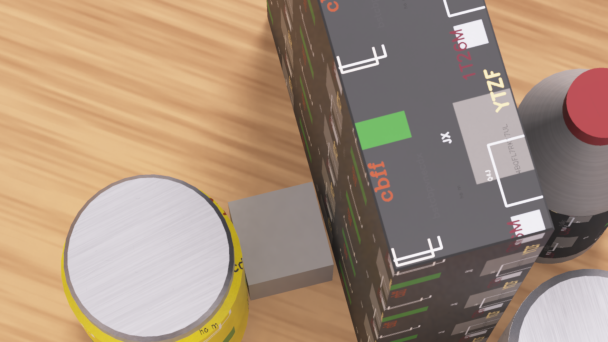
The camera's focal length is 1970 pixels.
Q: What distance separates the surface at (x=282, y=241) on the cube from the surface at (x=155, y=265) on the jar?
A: That's roughly 11.3 cm.
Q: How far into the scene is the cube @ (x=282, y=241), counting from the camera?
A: Roughly 94.2 cm from the viewpoint.
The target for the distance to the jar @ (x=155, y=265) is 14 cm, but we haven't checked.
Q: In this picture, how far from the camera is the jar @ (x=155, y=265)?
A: It's 84.3 cm away.
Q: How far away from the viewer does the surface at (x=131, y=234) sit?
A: Estimated at 84.6 cm.
